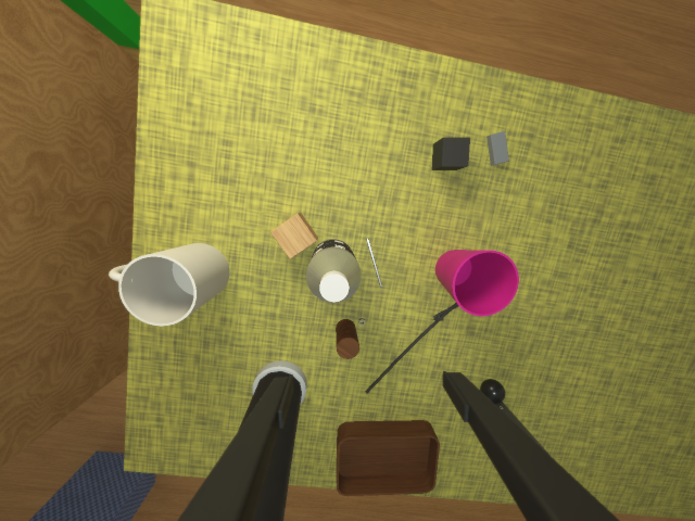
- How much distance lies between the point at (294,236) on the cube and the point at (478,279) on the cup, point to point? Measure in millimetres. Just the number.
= 295
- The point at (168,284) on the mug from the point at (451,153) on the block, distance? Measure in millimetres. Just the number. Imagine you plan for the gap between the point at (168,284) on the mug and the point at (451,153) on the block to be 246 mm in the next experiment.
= 458
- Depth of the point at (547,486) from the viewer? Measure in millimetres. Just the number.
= 63
